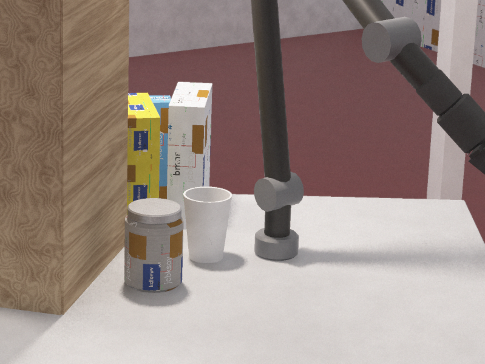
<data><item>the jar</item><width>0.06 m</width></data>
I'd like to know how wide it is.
The jar measures 0.06 m across.
